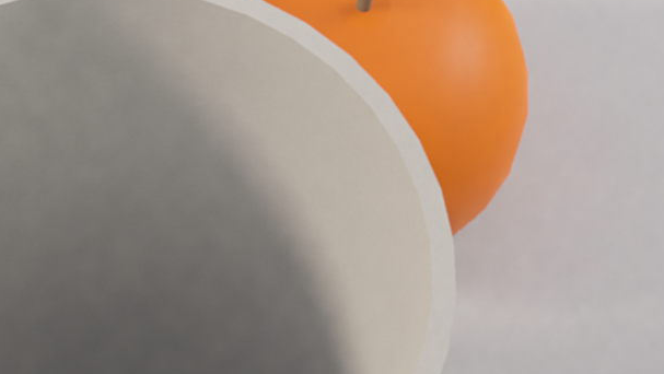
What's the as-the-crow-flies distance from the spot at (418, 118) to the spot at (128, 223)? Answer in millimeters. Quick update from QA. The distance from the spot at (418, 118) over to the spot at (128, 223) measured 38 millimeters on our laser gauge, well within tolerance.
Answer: 38 millimeters.
